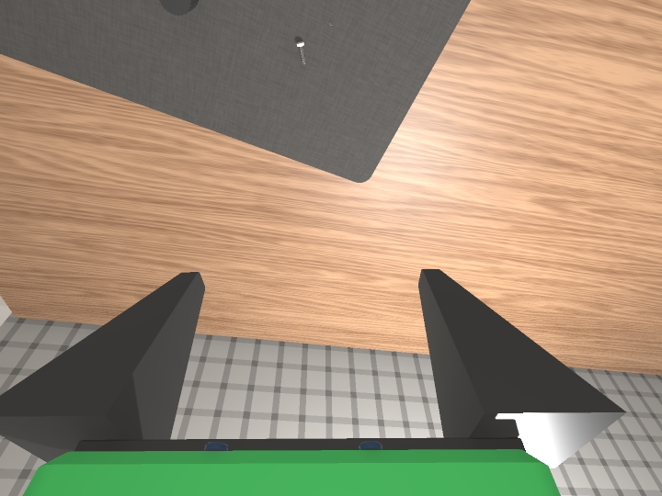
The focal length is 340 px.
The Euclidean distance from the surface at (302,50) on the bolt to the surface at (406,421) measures 24 inches.
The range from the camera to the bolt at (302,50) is 13 inches.
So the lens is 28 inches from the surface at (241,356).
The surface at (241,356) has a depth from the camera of 28 inches.
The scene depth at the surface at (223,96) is 16 inches.
